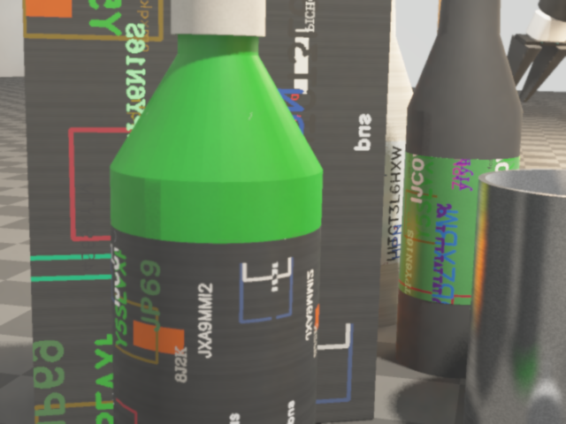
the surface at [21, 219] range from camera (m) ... 0.85
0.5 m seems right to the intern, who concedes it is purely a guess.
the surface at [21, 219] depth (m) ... 0.85
